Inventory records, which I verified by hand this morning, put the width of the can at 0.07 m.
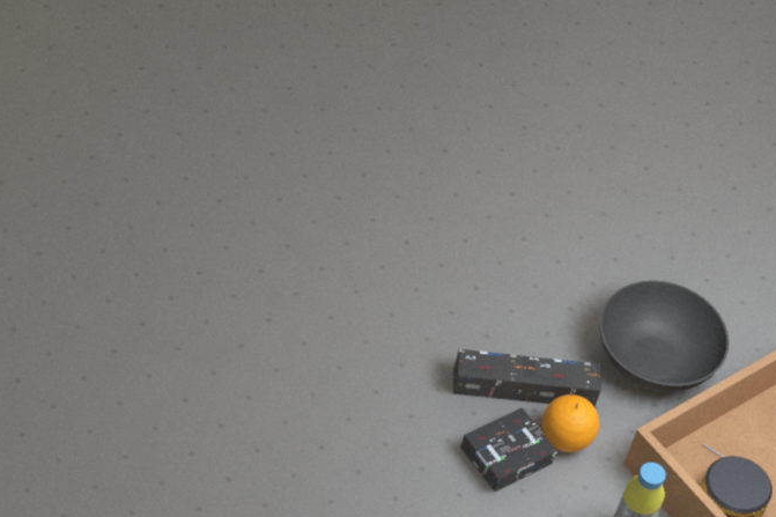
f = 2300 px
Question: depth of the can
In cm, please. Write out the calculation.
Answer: Real span ≈ 7.0 cm (given)
Edges: (714, 462), (764, 511)
Span in pixels = √((764 − 714)² + (511 − 462)²) = 70 px
Depth = focal length × real span ÷ span in pixels = 2300 × 7.0 ÷ 70 = 230.0 cm
